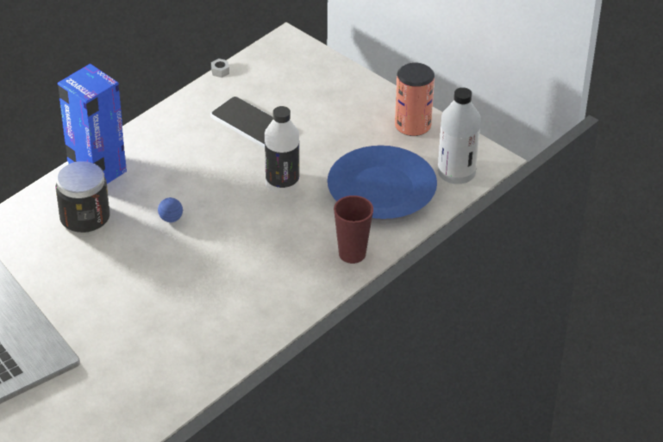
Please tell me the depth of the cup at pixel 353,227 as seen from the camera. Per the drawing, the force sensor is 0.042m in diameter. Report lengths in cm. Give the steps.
Actual span ≈ 11.2 cm
Opposite edges: (353, 196), (353, 263)
Span in the image = 263 − 196 = 67 px
Focal length ≈ 1760 px
Distance = focal length × actual span / span in the image = 1760 × 11.2 / 67 = 294.2 cm
